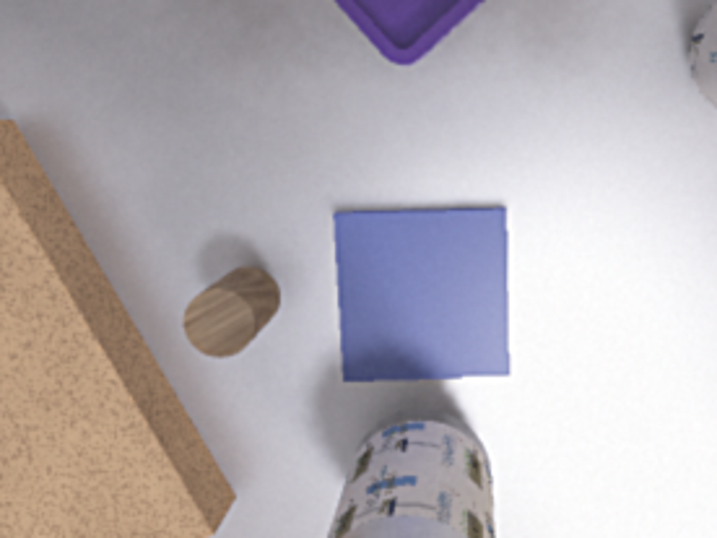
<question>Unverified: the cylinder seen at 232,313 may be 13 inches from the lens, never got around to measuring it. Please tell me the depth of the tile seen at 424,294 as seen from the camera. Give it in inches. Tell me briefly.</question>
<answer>It's roughly 15.3 inches from the lens.</answer>
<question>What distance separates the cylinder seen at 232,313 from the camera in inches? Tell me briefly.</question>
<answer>It's roughly 14.1 inches from the lens.</answer>
